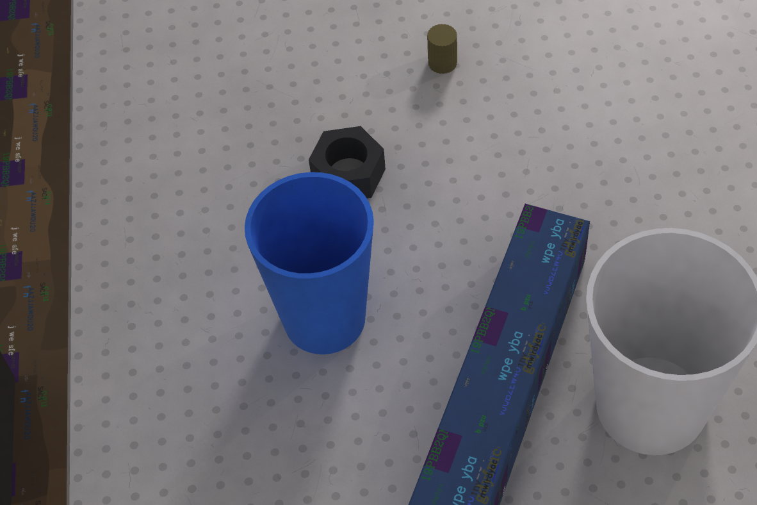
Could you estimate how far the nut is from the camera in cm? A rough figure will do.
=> ~85 cm
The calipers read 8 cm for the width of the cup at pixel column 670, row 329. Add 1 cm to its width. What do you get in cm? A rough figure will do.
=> 9 cm
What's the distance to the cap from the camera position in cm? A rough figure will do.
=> ~87 cm
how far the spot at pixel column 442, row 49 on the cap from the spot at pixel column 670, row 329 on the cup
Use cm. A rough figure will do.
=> ~24 cm
